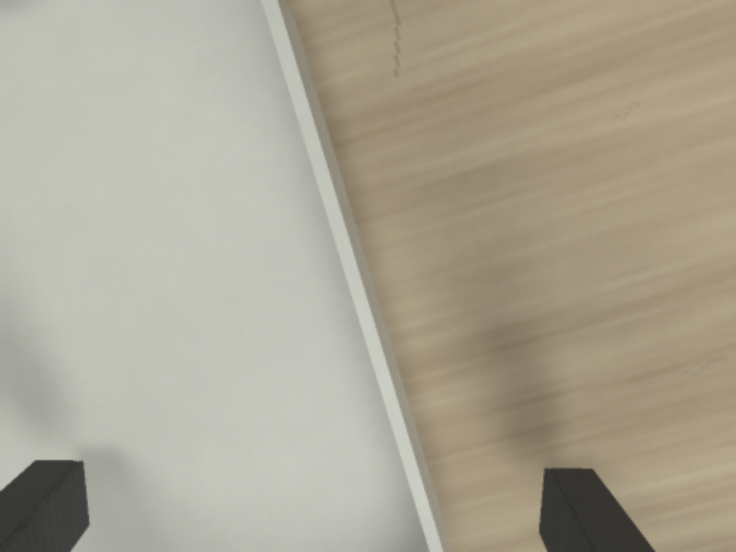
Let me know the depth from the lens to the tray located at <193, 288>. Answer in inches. 4.8 in
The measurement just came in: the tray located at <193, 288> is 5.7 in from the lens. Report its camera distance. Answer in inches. 5.7 in
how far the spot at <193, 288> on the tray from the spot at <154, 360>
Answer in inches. 0.8 in
